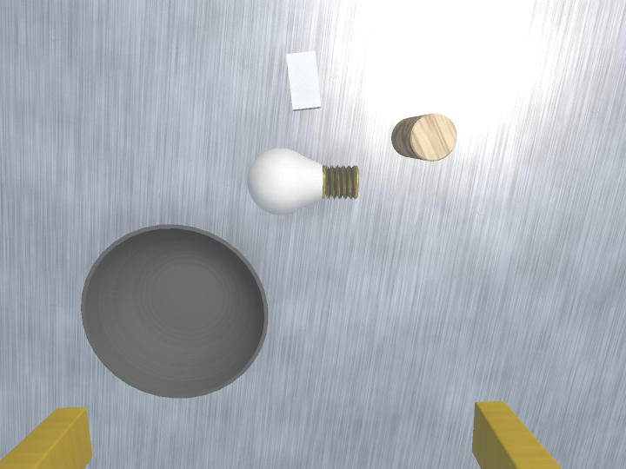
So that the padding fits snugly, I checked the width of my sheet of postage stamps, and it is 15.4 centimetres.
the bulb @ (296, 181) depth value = 30.8 centimetres
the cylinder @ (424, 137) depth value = 28.9 centimetres
